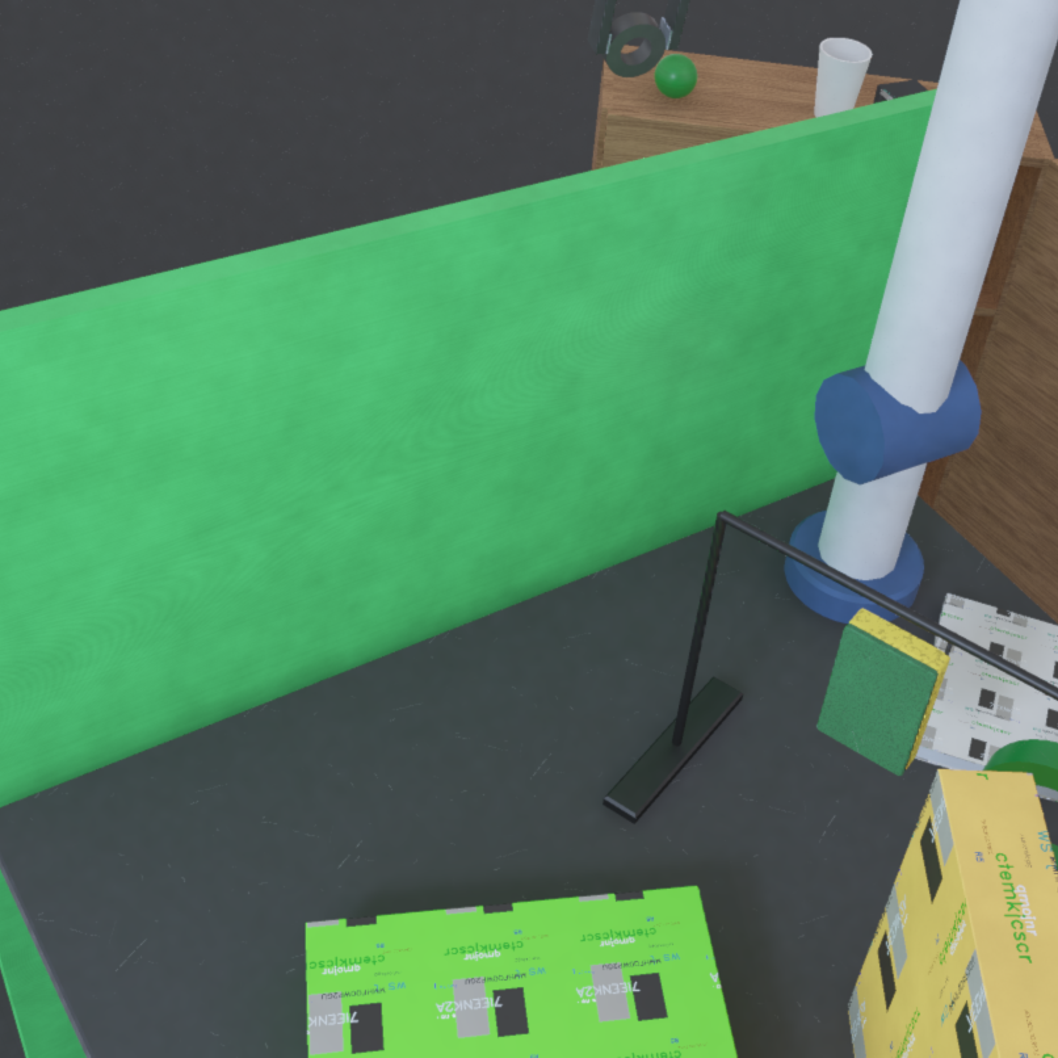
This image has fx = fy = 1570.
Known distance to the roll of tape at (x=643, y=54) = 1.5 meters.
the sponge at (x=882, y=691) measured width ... 0.07 meters.
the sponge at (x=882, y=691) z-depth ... 1.05 meters.
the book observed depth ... 1.31 meters.
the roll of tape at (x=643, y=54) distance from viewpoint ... 1.5 meters.
